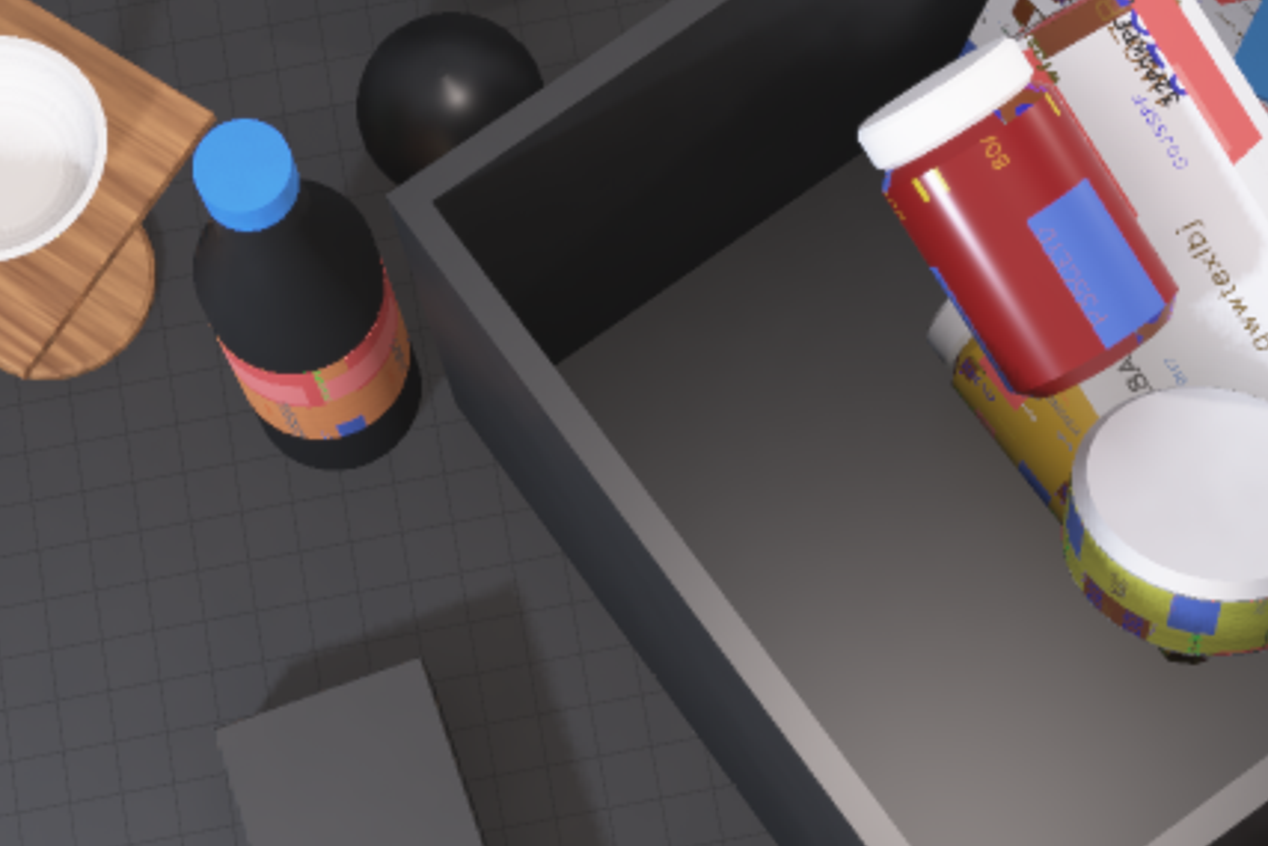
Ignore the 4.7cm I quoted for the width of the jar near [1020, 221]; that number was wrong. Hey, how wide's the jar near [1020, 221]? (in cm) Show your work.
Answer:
Depth ≈ 118.6 cm
Endpoints: (937, 273), (1102, 169)
Apparent size = sqrt((1102 - 937)^2 + (273 - 169)^2) = 195 px
Focal length ≈ 3910 px
Real size = depth * apparent size / focal length = 118.6 * 195 / 3910 = 5.9 cm
